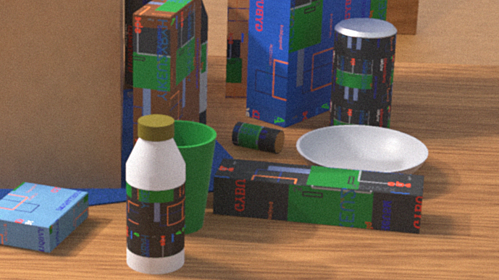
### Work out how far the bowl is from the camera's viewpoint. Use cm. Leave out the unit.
130

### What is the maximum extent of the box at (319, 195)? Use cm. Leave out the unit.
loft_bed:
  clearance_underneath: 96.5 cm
19

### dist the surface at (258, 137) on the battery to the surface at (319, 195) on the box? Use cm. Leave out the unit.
18.1

